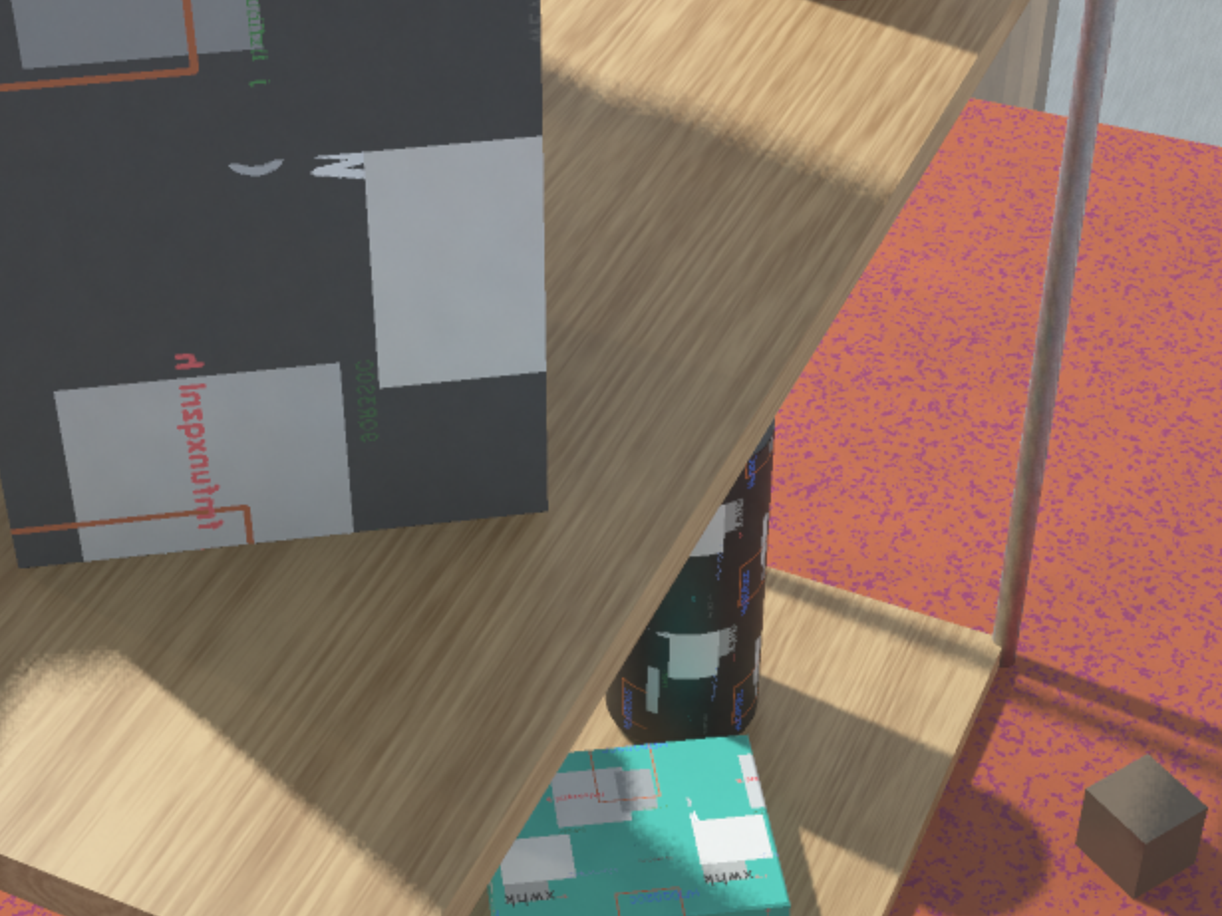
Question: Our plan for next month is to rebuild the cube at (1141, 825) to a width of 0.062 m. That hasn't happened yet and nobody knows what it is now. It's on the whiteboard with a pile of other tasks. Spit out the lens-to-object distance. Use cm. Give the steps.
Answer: True size ≈ 3.9 cm
Endpoints: (1097, 781), (1182, 867)
Size in the image = √((1182 - 1097)² + (867 - 781)²) = 121 px
Focal length ≈ 2410 px
Depth = focal length × true size / size in the image = 2410 × 3.9 / 121 = 77.7 cm
